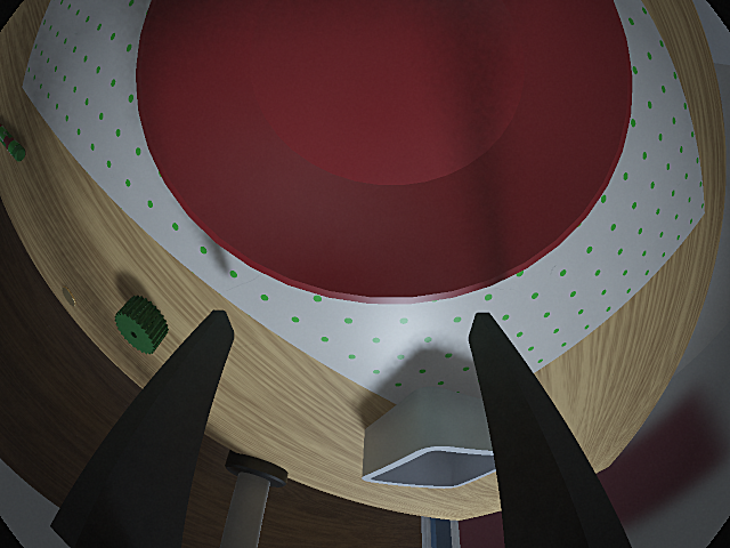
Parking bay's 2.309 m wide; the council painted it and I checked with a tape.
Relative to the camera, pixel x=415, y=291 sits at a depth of 0.095 m.
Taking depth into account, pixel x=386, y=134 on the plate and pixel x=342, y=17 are 0.046 m apart.
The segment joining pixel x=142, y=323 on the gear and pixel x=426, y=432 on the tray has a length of 0.183 m.
